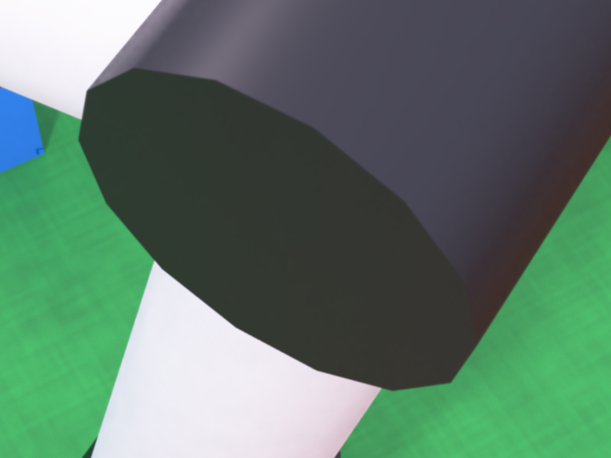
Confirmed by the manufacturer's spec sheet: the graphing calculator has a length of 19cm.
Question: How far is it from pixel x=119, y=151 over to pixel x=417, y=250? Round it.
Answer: 8cm

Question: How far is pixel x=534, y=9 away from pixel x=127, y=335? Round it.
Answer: 65cm

